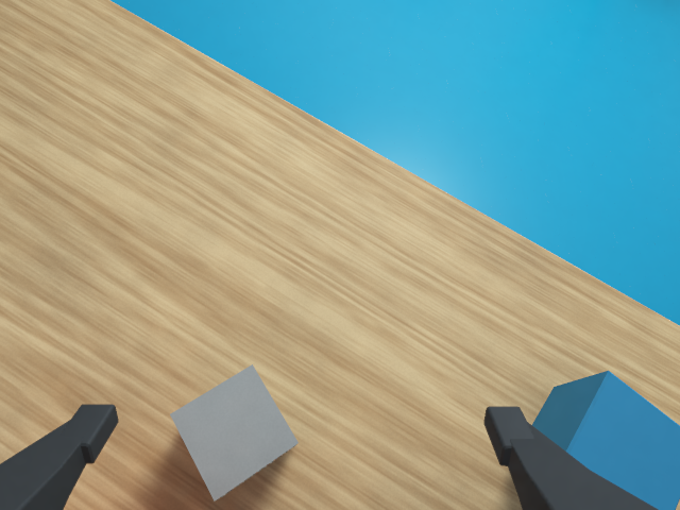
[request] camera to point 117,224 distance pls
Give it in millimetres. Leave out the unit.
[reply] 257
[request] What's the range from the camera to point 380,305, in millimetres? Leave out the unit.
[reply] 259
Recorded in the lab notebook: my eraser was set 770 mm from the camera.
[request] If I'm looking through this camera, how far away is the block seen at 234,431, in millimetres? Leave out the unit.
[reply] 188
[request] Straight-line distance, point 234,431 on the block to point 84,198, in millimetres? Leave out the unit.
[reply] 159
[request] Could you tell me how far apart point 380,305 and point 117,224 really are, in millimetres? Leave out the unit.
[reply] 150
